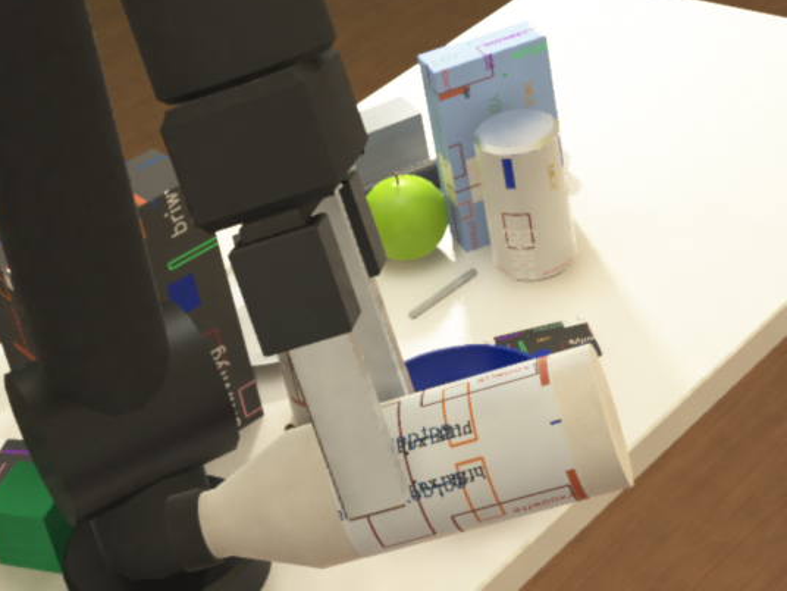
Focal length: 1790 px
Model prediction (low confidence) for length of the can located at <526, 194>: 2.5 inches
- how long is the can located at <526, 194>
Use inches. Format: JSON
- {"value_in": 5.3}
